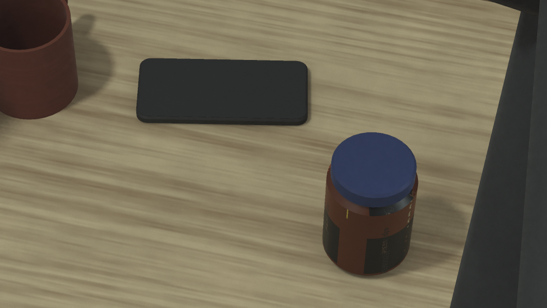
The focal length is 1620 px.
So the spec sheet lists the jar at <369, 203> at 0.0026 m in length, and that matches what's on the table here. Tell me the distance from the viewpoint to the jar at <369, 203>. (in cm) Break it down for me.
0.0026 m can't be right, so I'll go by the picture.
Physical size ≈ 11.3 cm
Opposite edges: (360, 274), (378, 132)
Apparent size = √((378 - 360)² + (274 - 132)²) = 143 px
Depth = focal length · physical size / apparent size = 1620 · 11.3 / 143 = 128.0 cm
